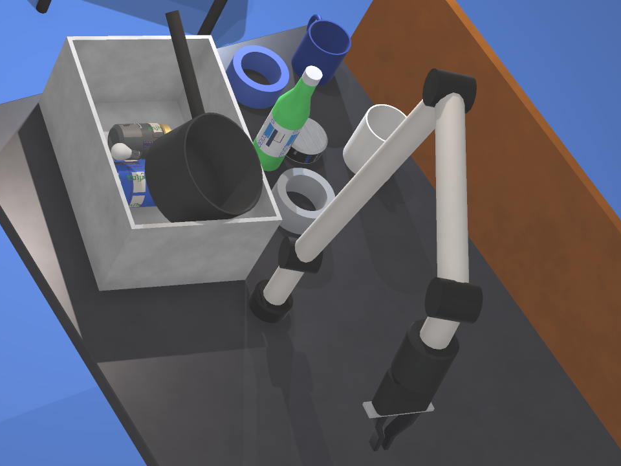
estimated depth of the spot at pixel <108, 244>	3.02 m
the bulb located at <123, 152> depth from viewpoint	3.15 m
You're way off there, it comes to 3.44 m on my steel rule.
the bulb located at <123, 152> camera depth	3.44 m
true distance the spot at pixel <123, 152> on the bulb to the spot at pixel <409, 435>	0.71 m
